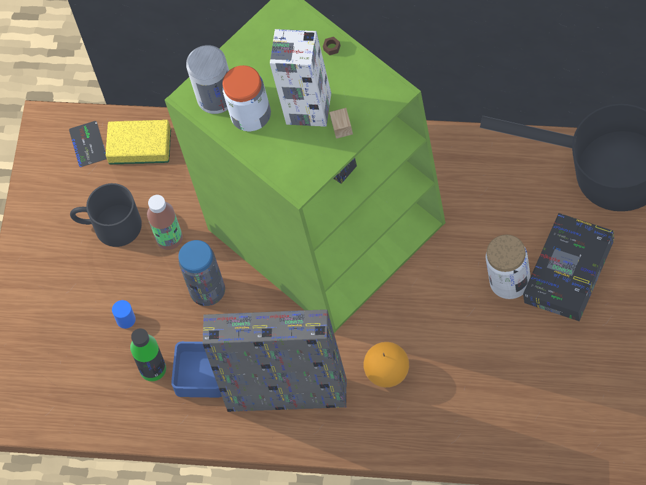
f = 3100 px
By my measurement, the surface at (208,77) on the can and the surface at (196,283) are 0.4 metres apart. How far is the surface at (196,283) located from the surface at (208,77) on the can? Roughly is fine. 0.4 metres
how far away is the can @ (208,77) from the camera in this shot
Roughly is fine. approx. 3.9 metres
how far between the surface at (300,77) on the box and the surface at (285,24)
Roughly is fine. approx. 0.2 metres
